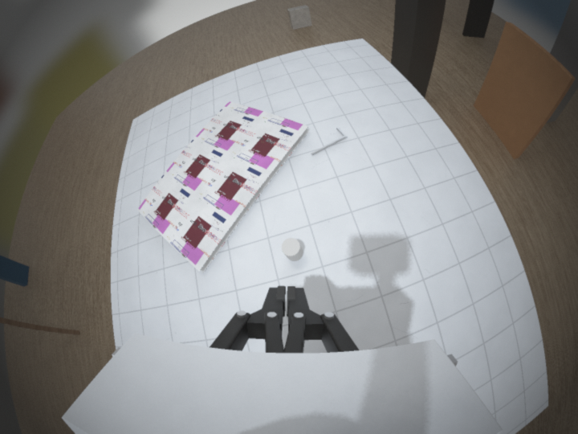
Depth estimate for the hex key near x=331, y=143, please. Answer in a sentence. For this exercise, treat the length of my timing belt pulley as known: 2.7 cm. Measured from the camera, the hex key near x=331, y=143 is 31.6 cm away.
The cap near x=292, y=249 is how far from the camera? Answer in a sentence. Relative to the camera, the cap near x=292, y=249 sits at a depth of 24.6 cm.
